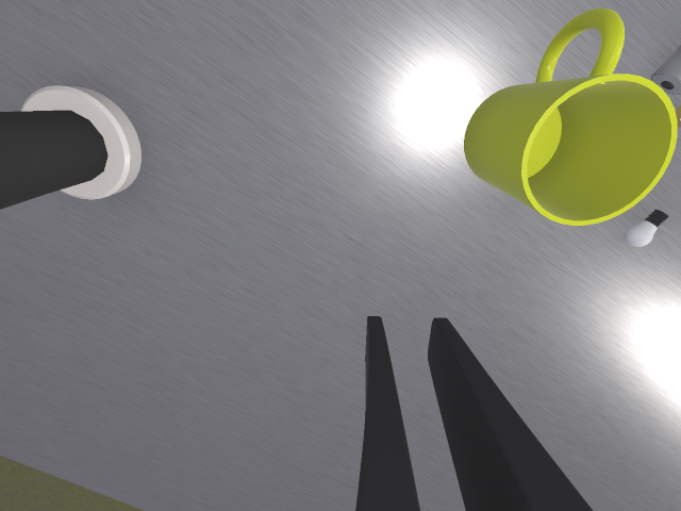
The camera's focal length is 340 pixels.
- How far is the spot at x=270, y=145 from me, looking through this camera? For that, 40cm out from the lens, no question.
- 40cm
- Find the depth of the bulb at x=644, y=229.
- approximately 40.4cm
